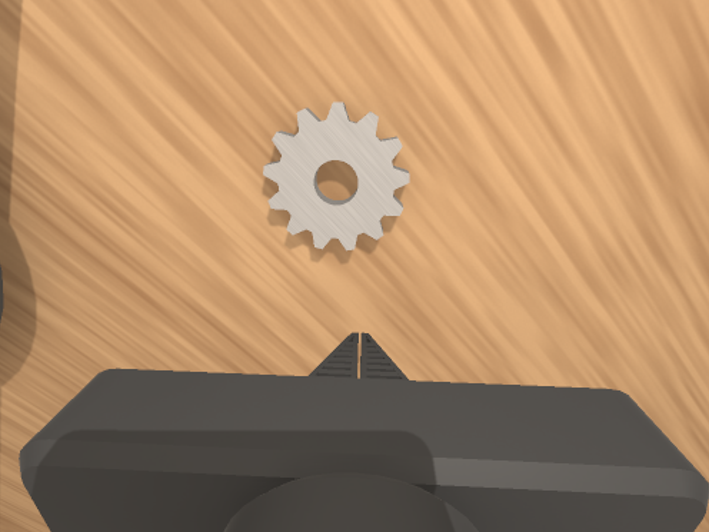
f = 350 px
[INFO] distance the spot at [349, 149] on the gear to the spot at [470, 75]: 4.7 cm.
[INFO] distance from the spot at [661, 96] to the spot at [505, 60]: 5.4 cm.
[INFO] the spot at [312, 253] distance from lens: 14.5 cm.
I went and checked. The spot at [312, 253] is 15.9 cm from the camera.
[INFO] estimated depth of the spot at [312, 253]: 15.9 cm.
